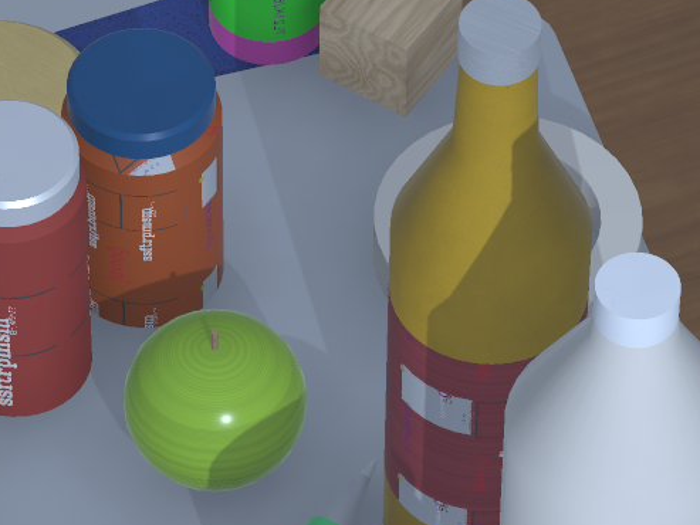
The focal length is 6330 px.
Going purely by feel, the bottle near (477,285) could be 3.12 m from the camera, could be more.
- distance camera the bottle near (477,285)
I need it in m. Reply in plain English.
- The camera sees the bottle near (477,285) at a depth of 2.35 m.
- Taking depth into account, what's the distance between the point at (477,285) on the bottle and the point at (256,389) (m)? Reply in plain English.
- Measured point to point, the point at (477,285) on the bottle and the point at (256,389) are 0.16 m apart.
